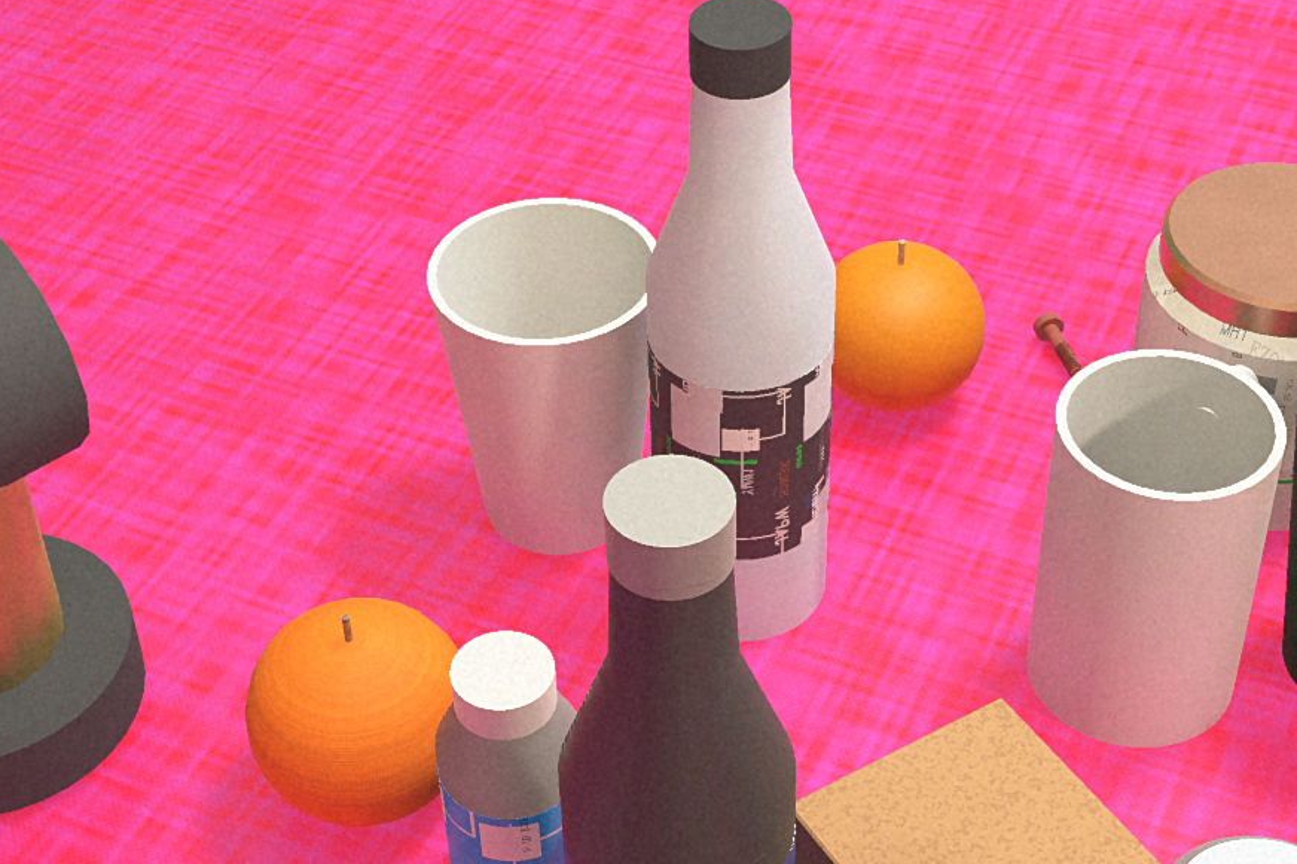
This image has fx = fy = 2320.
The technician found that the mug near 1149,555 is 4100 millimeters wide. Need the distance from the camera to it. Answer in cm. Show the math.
4100 millimeters can't be right, so I'll go by the picture.
True size ≈ 6.6 cm
Edges: (1043, 525), (1257, 570)
Size in the image = √((1257 - 1043)² + (570 - 525)²) = 219 px
Distance from the camera = focal length × true size / size in the image = 2320 × 6.6 / 219 = 69.9 cm
